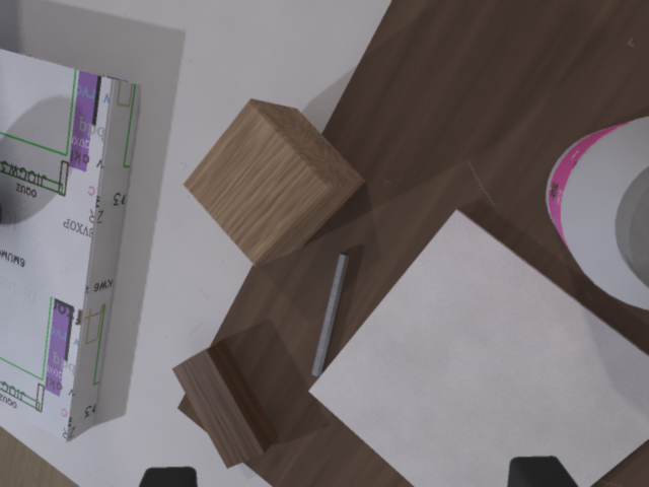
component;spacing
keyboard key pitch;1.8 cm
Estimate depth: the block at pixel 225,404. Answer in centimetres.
about 23 cm
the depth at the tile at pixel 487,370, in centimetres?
about 19.6 cm
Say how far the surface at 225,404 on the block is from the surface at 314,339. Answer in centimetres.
about 5.2 cm
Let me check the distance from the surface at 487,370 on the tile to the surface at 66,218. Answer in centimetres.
about 20.6 cm
